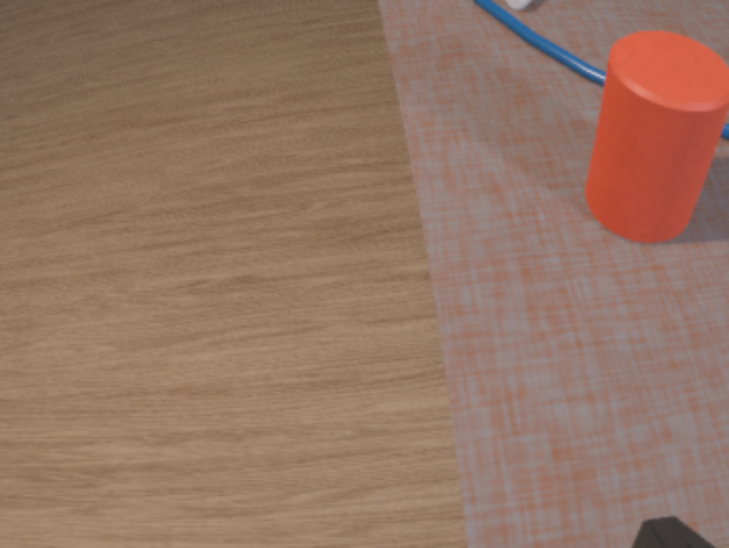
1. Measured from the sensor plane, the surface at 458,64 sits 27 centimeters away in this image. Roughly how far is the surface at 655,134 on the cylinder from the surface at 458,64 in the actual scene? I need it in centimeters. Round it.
Measured in 3D, the distance from the surface at 655,134 on the cylinder to the surface at 458,64 is 12 centimeters.
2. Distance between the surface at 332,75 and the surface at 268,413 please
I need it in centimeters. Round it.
The distance from the surface at 332,75 to the surface at 268,413 is 112 centimeters.
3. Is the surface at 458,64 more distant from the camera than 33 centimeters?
no
